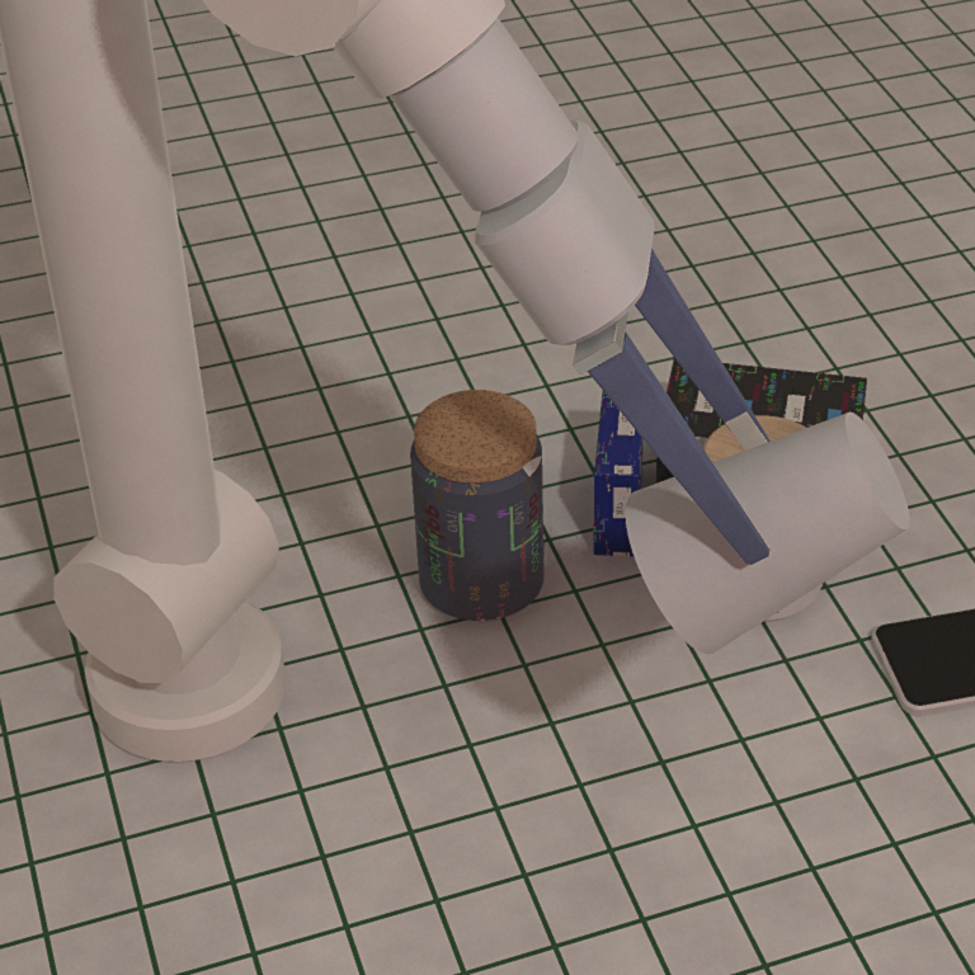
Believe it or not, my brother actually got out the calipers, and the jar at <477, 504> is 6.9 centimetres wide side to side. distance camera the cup 81.5 centimetres.
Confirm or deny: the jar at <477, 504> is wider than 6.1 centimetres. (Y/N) Y.
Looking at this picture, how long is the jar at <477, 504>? 12.9 centimetres.
